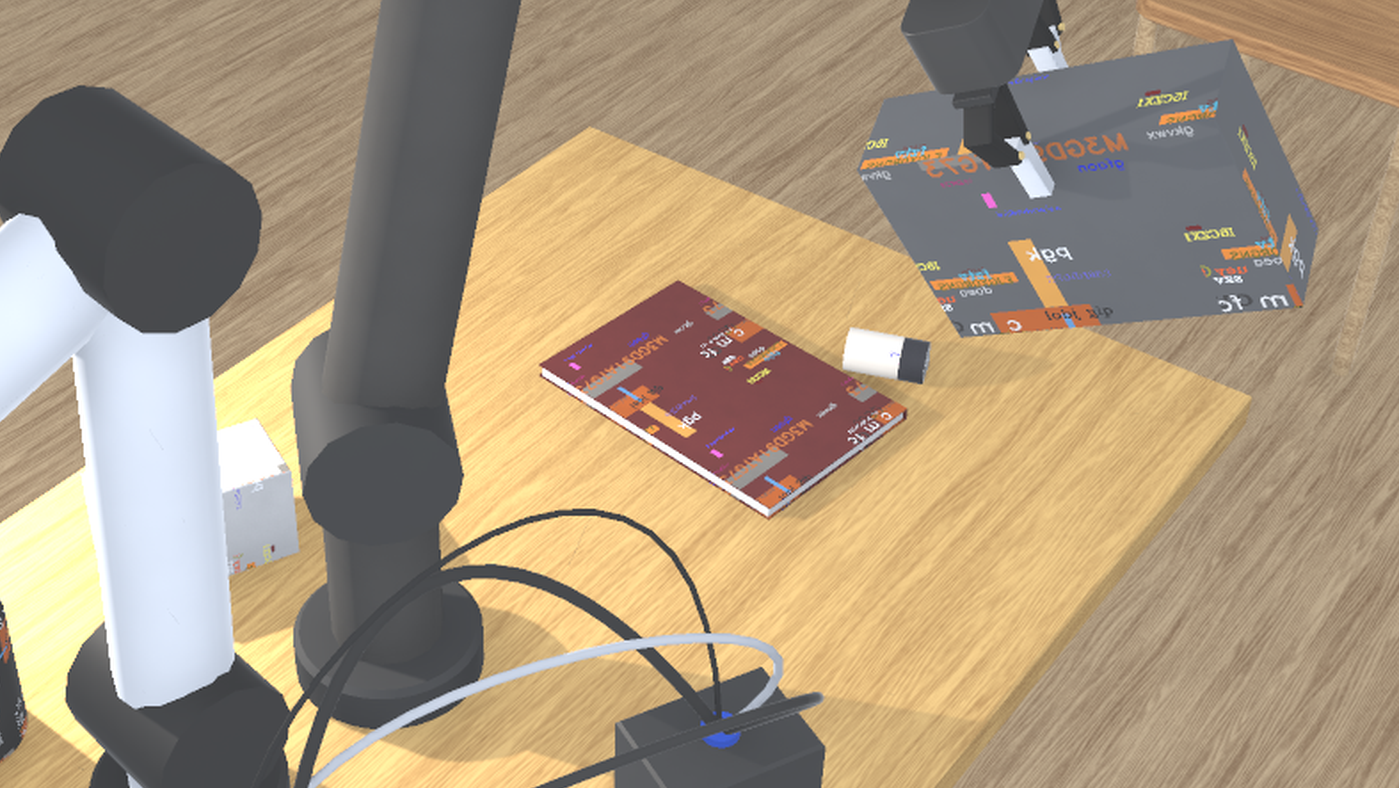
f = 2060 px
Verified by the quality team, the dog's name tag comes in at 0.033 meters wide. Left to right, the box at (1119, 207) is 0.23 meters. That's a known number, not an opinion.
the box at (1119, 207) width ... 0.23 meters
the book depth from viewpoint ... 1.565 meters
